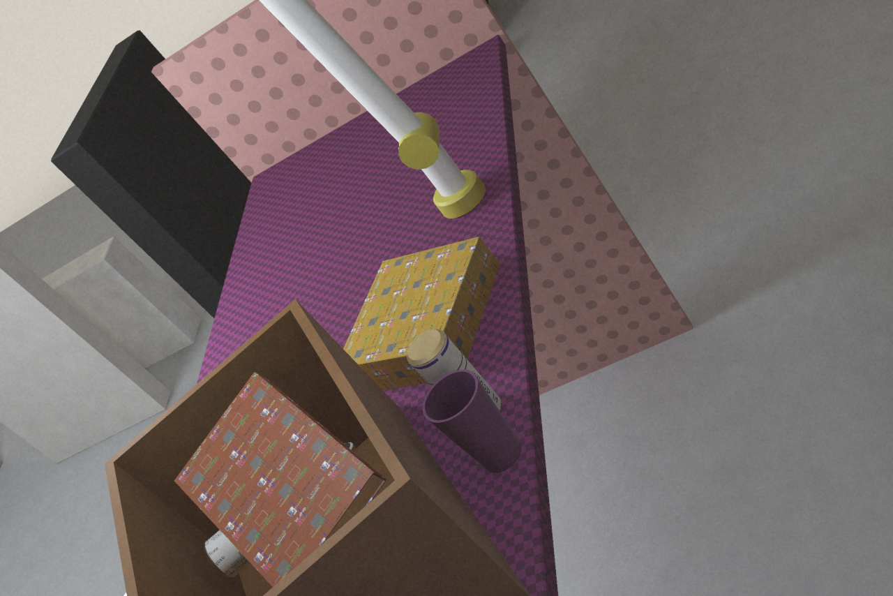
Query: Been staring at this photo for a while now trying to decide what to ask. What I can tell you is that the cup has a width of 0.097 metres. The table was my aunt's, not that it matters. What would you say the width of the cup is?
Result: The width of the cup is 0.097 metres.
